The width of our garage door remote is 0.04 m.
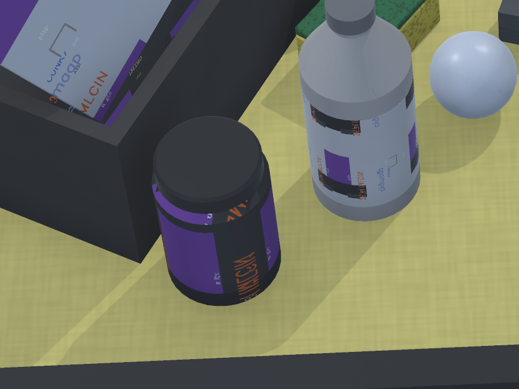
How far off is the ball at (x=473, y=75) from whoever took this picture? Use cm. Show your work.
True size ≈ 5.6 cm
Edges: (429, 74), (516, 74)
Apparent size = 516 − 429 = 87 px
Focal length ≈ 2940 px
Distance = focal length × true size / apparent size = 2940 × 5.6 / 87 = 189.2 cm
